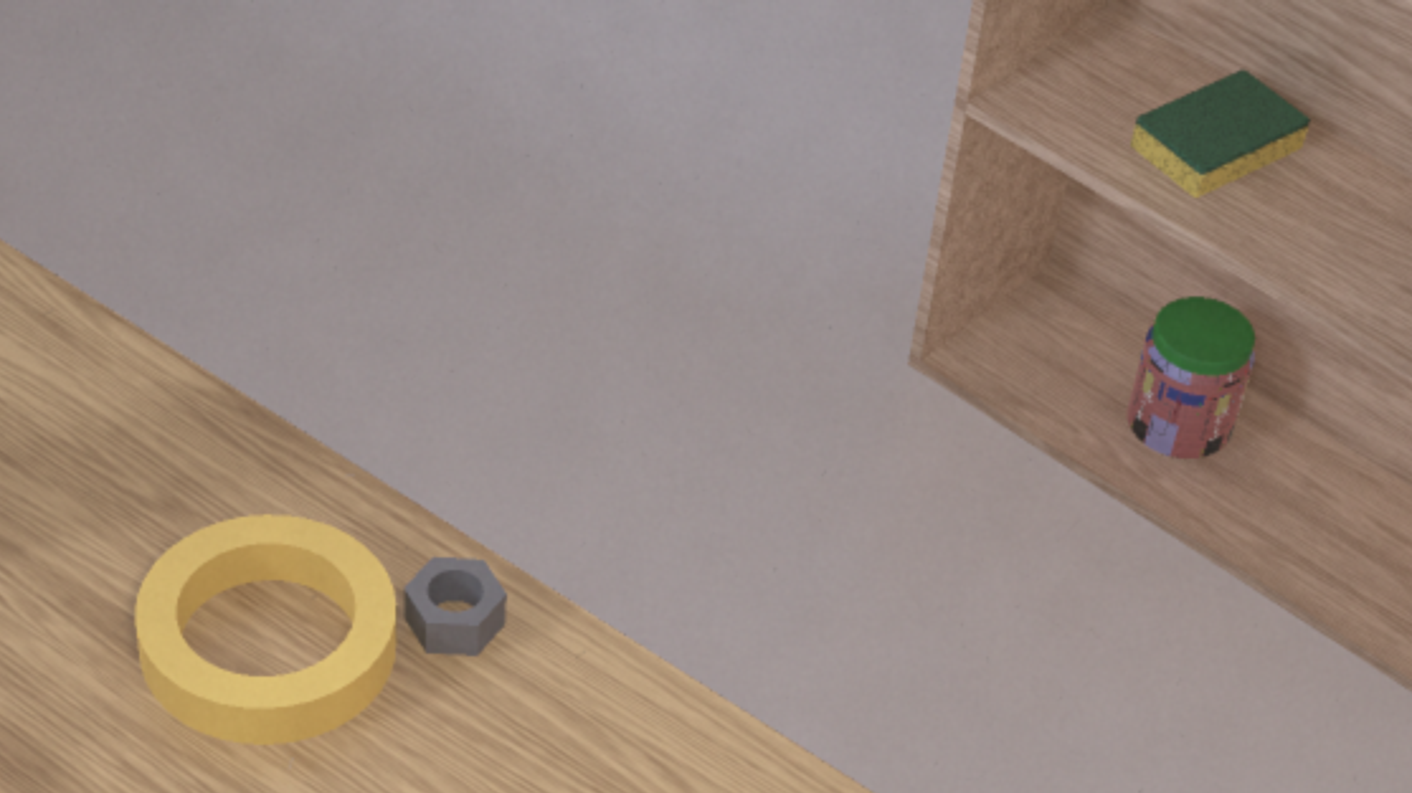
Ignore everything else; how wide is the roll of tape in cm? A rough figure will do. 11 centimeters
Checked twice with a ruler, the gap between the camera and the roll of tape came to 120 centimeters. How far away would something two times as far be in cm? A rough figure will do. 240 centimeters
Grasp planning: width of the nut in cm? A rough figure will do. 4 centimeters
